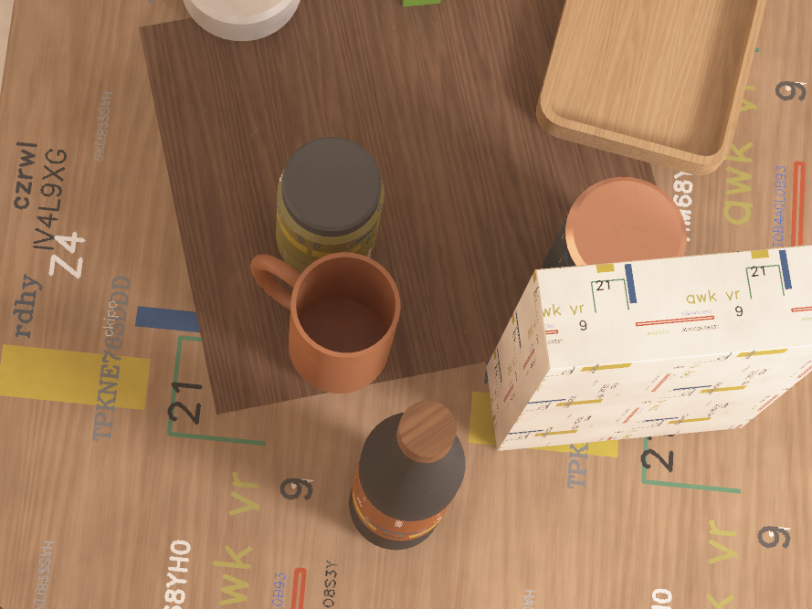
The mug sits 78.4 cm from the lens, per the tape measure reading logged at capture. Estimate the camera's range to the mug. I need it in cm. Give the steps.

Depth: about 78.4 cm (given)
Answer: 78.4 cm
